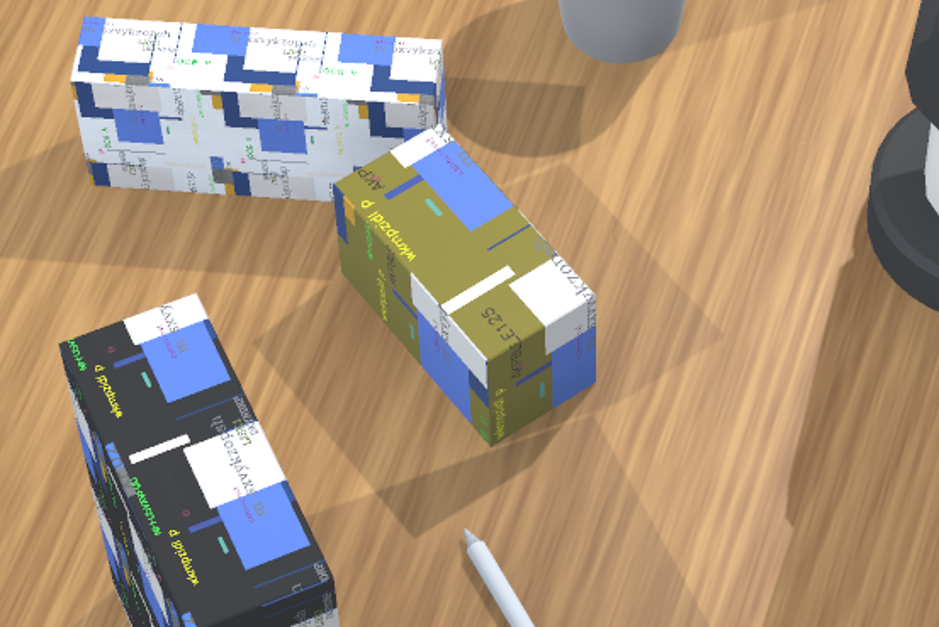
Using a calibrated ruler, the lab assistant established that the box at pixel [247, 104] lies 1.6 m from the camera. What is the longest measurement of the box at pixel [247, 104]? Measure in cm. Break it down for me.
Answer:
Depth ≈ 160.0 cm, as given
Edges: (75, 100), (445, 124)
Apparent size = √((445 − 75)² + (124 − 100)²) = 371 px
Focal length ≈ 3420 px
Actual size = depth × apparent size ÷ focal length = 160.0 × 371 ÷ 3420 = 17.4 cm
